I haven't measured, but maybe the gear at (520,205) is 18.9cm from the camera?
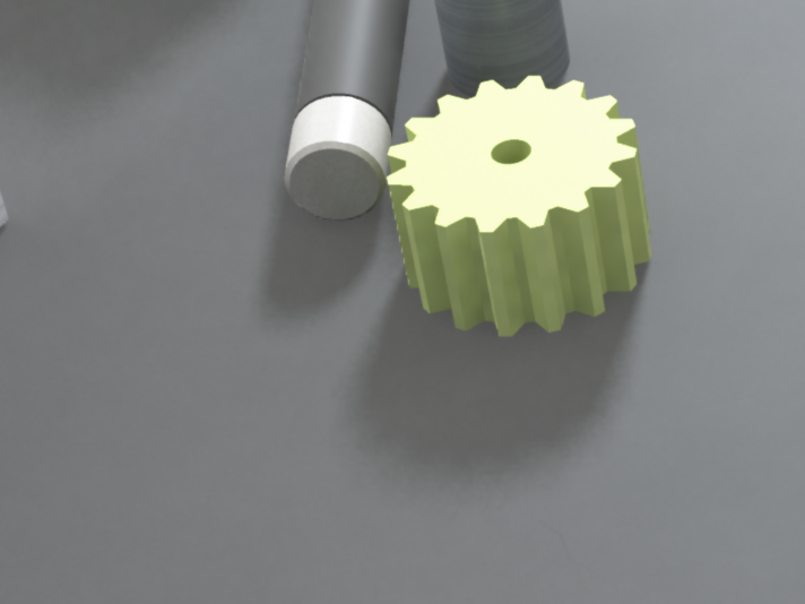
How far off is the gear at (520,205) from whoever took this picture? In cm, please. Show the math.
Real size: about 4.2 cm
Edges: (397, 224), (643, 188)
Apparent size = sqrt((643 - 397)^2 + (224 - 188)^2) = 249 px
Focal length: about 3260 px
Distance = focal length * real size / apparent size = 3260 * 4.2 / 249 = 55.0 cm
